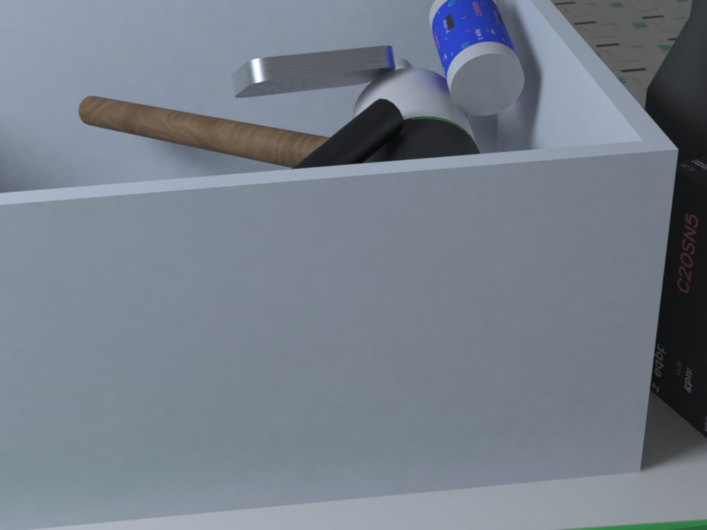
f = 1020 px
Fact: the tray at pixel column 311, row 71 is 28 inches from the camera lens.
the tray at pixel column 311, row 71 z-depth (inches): 28
